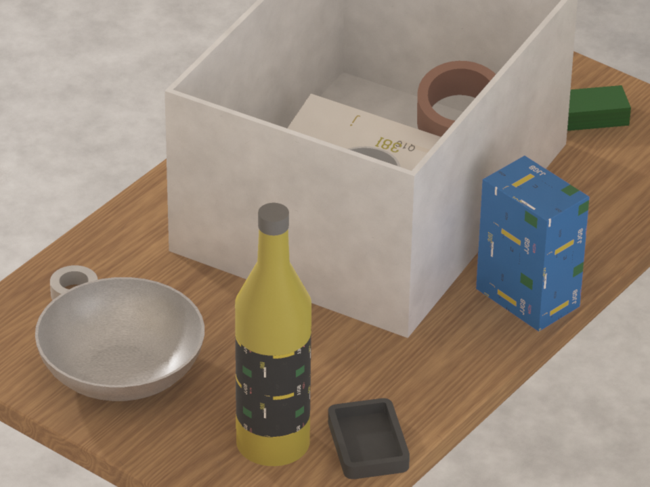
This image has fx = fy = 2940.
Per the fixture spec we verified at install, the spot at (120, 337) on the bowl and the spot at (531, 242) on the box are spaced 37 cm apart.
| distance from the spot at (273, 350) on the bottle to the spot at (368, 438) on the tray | 15 cm |
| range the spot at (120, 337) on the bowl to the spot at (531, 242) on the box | 37 cm |
